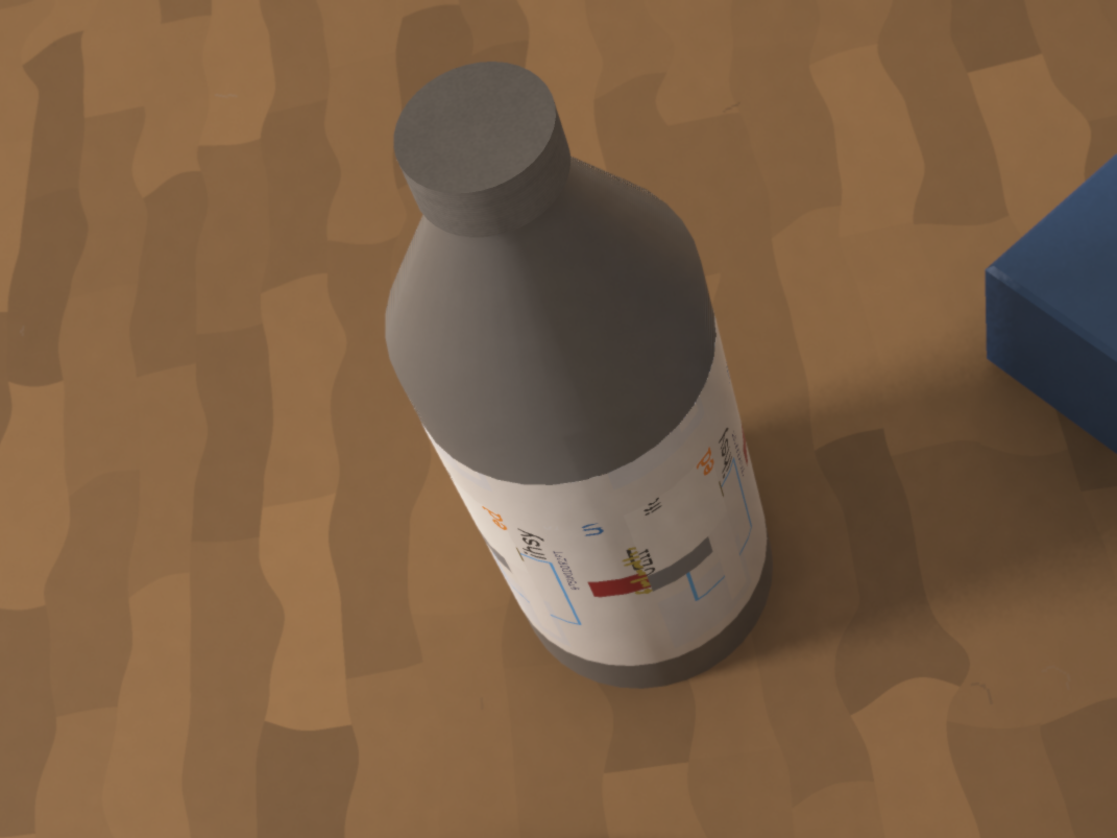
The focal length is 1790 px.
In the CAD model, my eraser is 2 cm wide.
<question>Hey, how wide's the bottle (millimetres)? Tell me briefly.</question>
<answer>It's about 64 millimeters across.</answer>
